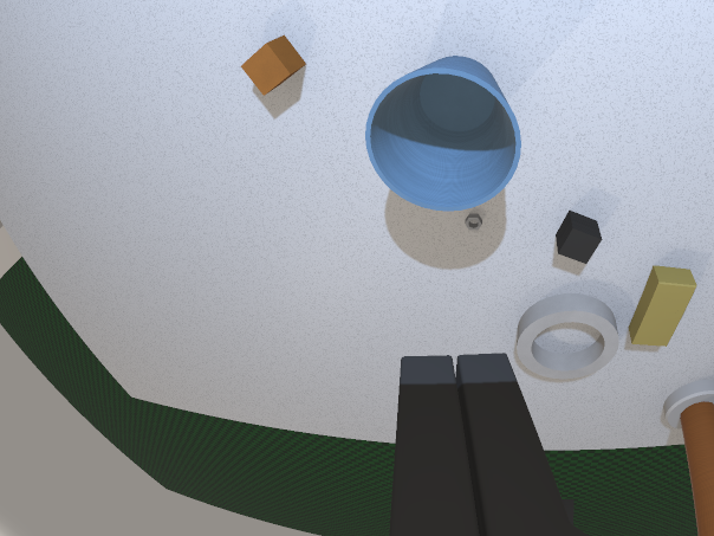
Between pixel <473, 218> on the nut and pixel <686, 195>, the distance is 186 mm.
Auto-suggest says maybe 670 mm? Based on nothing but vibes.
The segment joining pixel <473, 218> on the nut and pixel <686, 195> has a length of 186 mm.
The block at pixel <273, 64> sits 293 mm from the camera.
